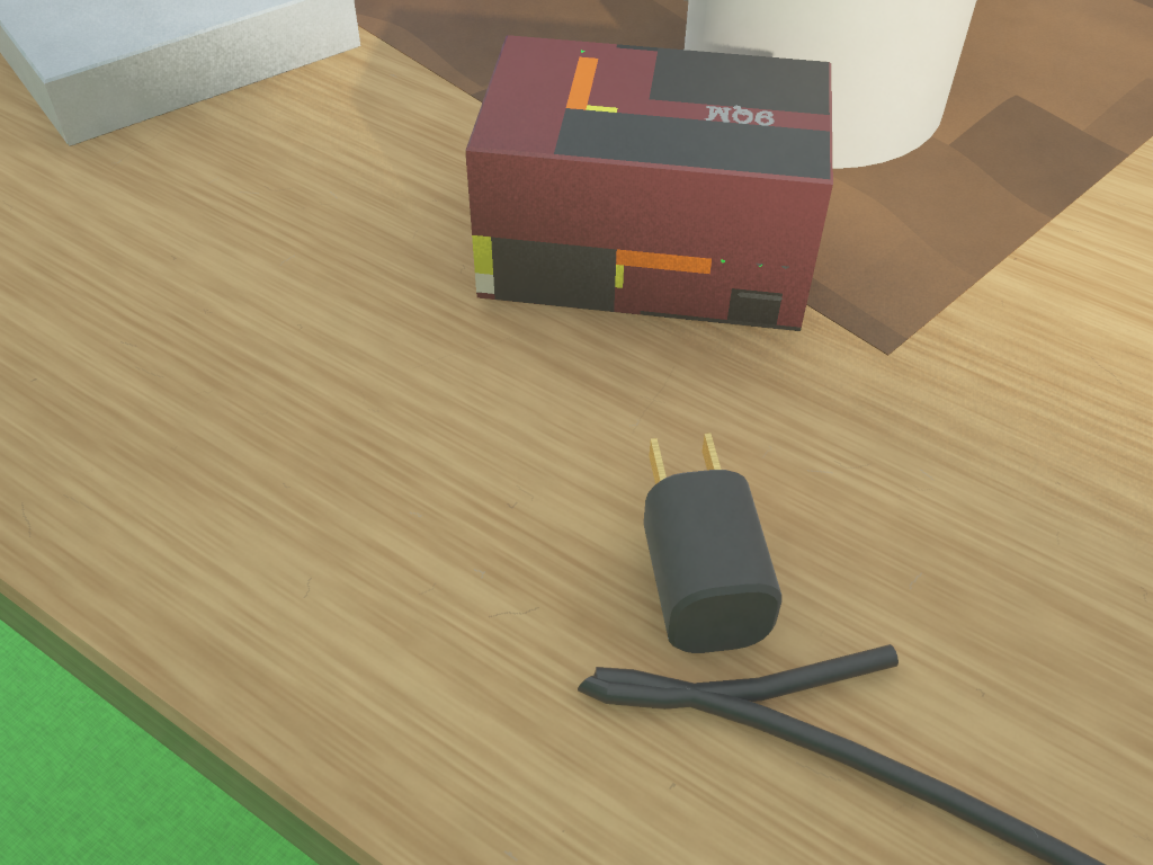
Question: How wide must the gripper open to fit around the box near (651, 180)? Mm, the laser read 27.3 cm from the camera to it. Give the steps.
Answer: Distance = 27.3 cm (given)
Edges: (466, 167), (828, 197)
Apparent size = sqrt((828 - 466)^2 + (197 - 167)^2) = 363 px
Focal length: about 1120 px
Real size = distance * apparent size / focal length = 27.3 * 363 / 1120 = 8.8 cm
